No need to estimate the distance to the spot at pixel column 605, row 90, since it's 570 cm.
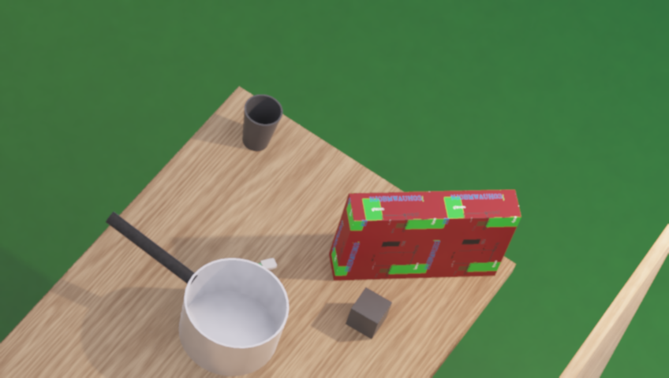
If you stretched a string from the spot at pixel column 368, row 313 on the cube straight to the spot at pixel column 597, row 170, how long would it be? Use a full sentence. In the real scene, the spot at pixel column 368, row 313 on the cube and the spot at pixel column 597, row 170 are separated by 142 cm, point to point.
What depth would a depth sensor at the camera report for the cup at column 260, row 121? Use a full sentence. The camera is separated from the cup at column 260, row 121 by 453 cm.
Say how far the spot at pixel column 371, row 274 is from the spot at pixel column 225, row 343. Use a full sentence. The 3D distance between the spot at pixel column 371, row 274 and the spot at pixel column 225, row 343 comes to 33 cm.
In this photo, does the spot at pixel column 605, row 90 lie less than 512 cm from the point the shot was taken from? No.
